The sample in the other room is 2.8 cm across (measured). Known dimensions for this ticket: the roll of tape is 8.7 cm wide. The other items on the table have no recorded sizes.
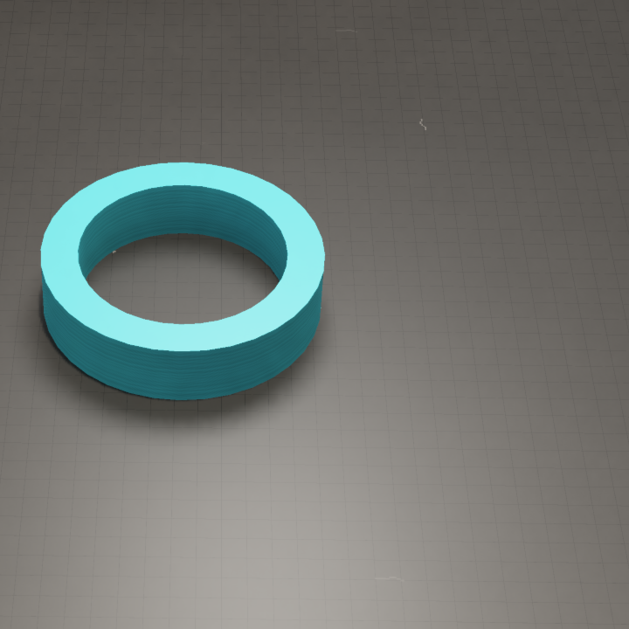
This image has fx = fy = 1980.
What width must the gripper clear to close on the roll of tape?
8.7 cm
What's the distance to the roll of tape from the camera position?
59.4 cm
